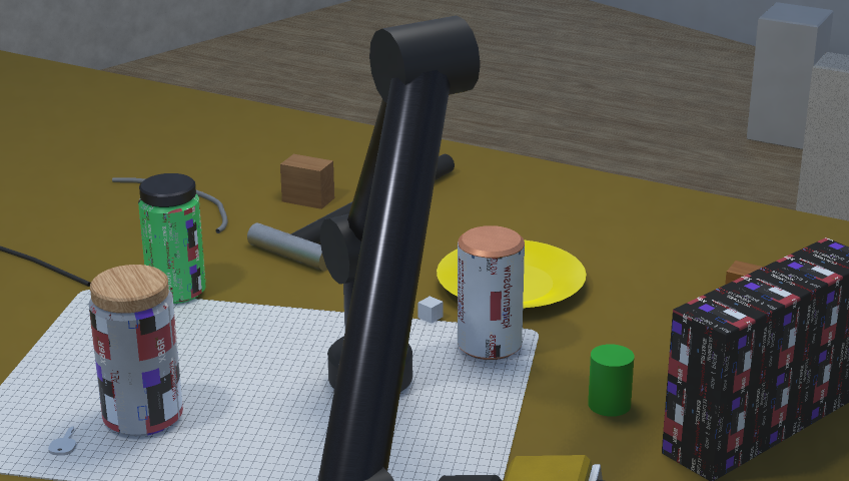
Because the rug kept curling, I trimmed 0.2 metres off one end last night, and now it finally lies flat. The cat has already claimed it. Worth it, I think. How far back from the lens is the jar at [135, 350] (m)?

Around 1.33 metres.

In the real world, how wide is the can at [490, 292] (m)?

Around 0.06 metres.

